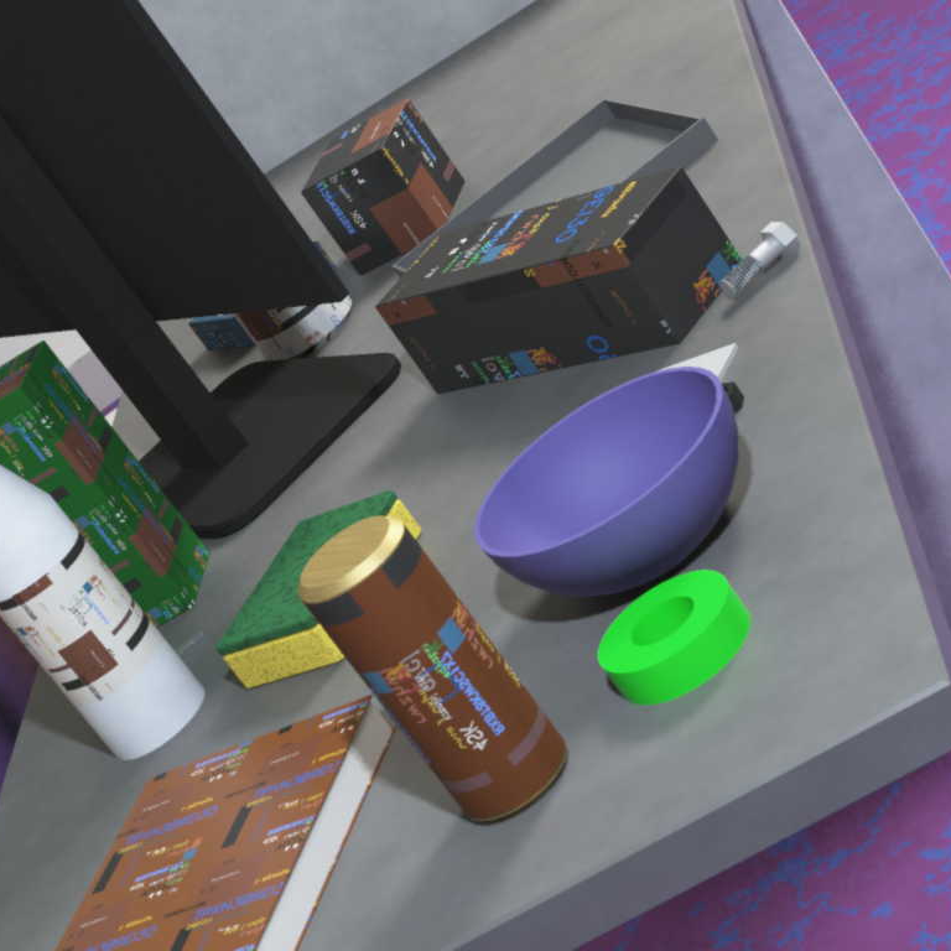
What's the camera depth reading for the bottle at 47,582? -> 137.4 cm
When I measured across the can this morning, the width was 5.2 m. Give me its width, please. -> I think there's been a mix-up: it looks like 5.2 cm, not 5.2 m.
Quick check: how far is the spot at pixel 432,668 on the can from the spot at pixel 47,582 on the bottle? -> 34.3 cm
